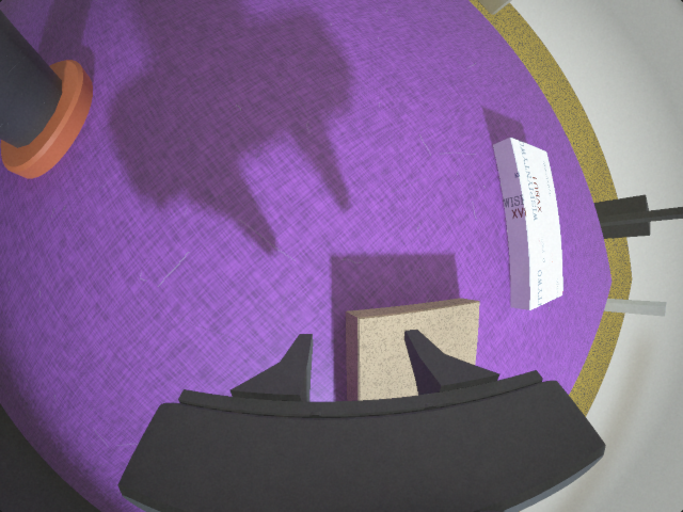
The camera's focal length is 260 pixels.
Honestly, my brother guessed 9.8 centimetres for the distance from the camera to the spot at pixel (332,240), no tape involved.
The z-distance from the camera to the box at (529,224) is 18.2 centimetres.
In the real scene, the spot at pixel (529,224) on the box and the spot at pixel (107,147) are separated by 31.5 centimetres, point to point.
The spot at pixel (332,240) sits 15.3 centimetres from the camera.
